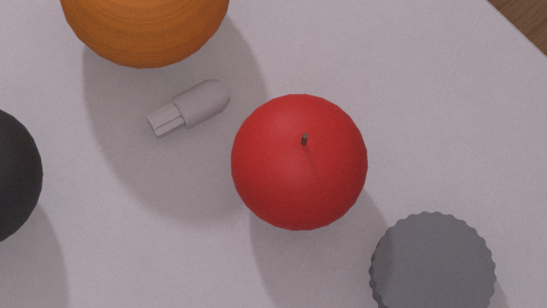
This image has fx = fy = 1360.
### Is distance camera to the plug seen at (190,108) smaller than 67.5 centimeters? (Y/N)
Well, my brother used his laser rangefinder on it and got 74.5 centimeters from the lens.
N.

